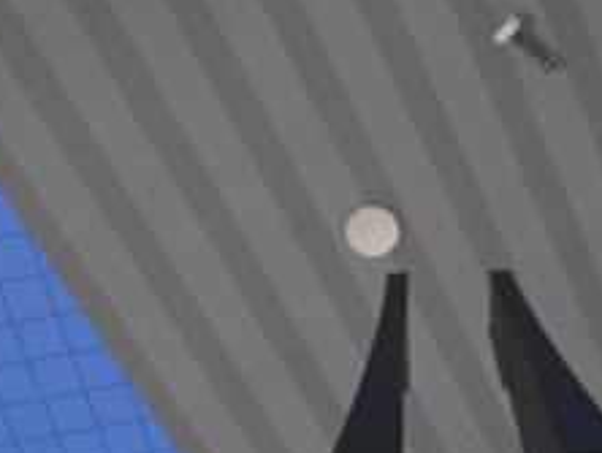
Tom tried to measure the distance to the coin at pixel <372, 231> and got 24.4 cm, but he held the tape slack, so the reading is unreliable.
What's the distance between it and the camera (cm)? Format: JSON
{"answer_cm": 29.1}
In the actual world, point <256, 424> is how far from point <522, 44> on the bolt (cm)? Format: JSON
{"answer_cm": 20.4}
